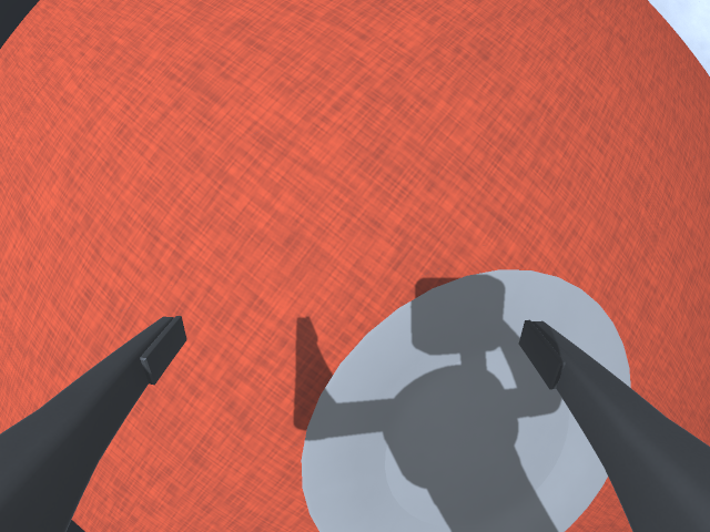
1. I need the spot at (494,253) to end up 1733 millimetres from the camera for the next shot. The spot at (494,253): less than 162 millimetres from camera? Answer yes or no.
No.
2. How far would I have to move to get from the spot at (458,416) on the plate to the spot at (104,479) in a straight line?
292 millimetres.
